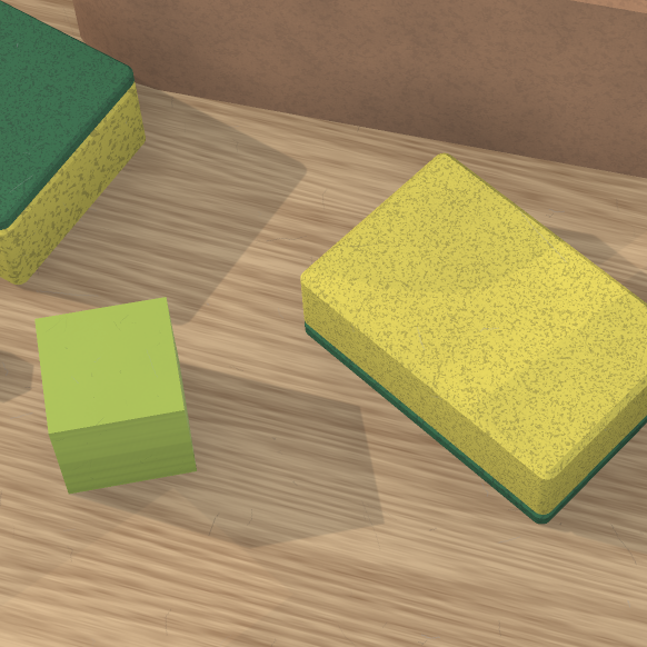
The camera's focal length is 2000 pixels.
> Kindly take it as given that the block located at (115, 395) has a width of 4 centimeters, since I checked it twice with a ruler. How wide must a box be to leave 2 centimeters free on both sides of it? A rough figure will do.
8 centimeters
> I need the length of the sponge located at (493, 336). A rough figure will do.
11 centimeters
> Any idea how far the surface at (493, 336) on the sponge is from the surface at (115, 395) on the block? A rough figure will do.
11 centimeters
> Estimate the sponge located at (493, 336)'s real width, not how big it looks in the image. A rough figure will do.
7 centimeters
